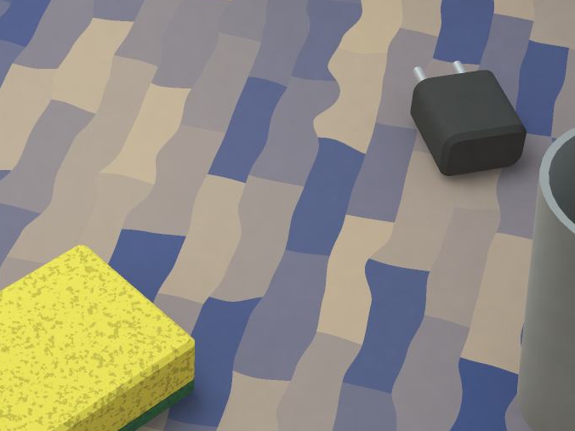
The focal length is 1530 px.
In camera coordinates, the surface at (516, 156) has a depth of 27 inches.
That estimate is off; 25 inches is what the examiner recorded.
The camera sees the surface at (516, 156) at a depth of 25 inches.
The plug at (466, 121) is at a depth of 25 inches.
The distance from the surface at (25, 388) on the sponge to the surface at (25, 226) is 4 inches.
